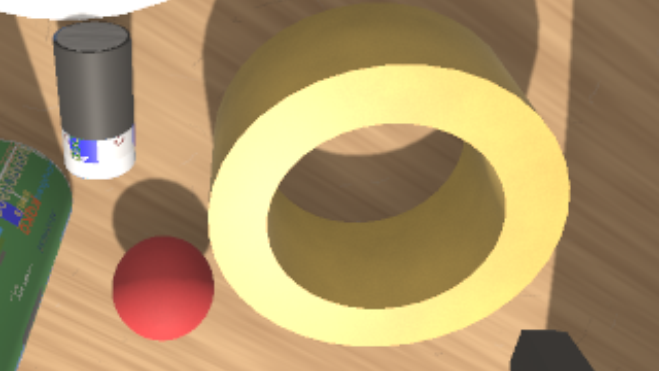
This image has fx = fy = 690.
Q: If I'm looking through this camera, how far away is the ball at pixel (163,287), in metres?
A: 0.257
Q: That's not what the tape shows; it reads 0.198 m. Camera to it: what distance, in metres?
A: 0.198
